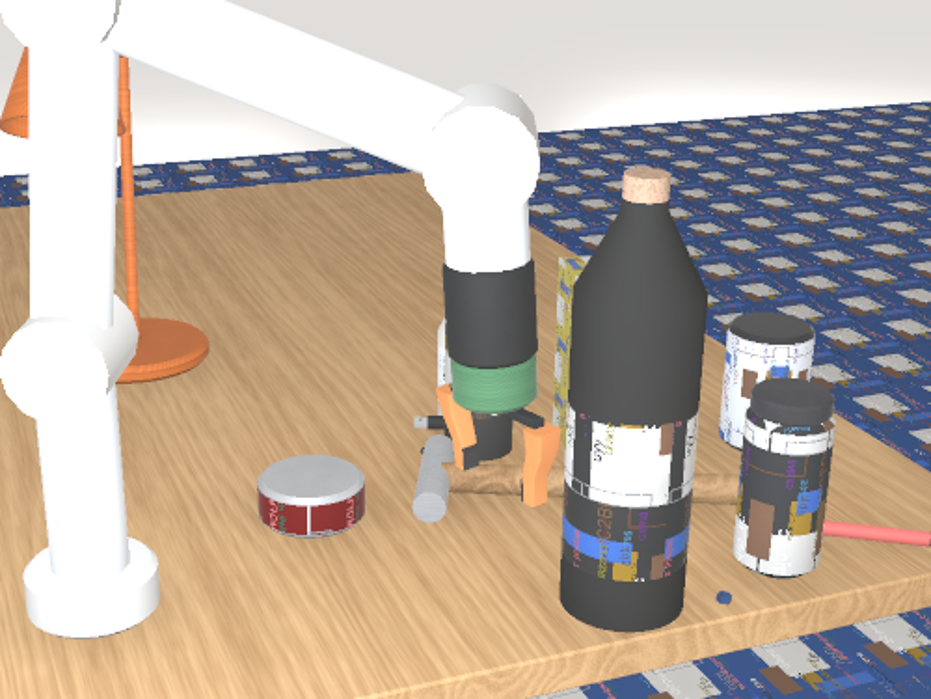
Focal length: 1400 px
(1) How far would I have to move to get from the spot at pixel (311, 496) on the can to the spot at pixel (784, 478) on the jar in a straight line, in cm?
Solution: 35.2 cm
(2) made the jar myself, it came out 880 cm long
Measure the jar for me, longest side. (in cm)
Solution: That 880 cm doesn't fit this picture. I'd estimate 14.6 cm.
